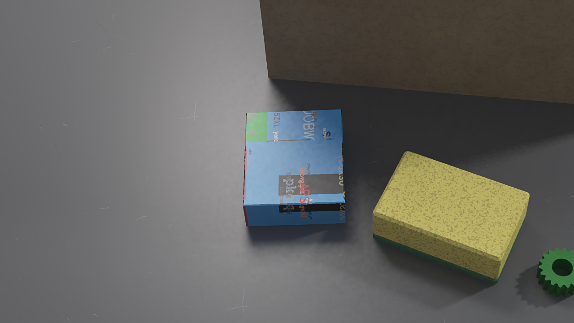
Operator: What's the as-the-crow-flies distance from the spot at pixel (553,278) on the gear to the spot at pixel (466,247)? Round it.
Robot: 6 centimetres
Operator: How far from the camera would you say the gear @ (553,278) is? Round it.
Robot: 73 centimetres
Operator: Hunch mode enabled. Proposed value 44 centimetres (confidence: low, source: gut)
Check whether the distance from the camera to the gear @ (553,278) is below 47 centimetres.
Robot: no
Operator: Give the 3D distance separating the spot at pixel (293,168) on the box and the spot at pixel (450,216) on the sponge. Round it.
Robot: 12 centimetres
